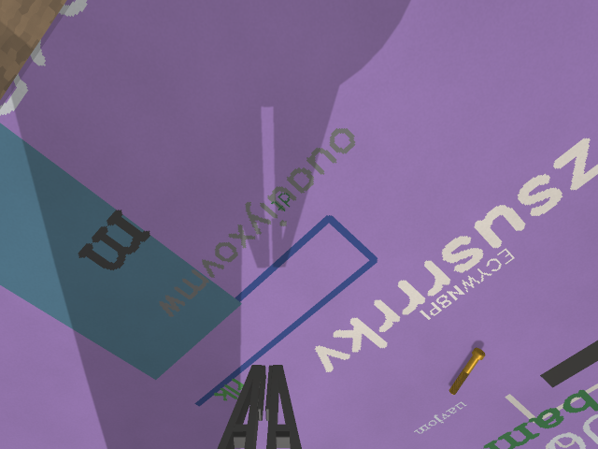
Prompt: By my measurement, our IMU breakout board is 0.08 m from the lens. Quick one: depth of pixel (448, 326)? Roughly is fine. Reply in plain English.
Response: Somewhere near 0.16 m.

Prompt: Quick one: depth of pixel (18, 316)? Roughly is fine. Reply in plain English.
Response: It's 0.15 m away.

